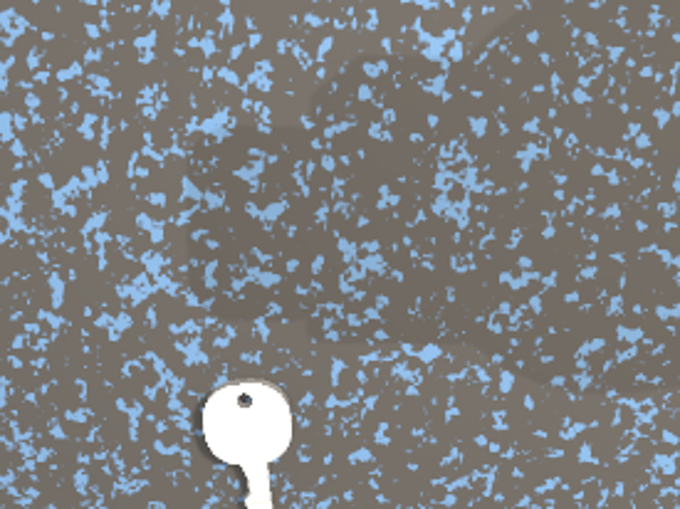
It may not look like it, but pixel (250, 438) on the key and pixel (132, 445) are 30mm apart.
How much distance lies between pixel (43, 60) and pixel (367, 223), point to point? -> 80mm.
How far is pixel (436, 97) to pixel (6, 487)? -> 141mm.
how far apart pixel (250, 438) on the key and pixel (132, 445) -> 30mm.
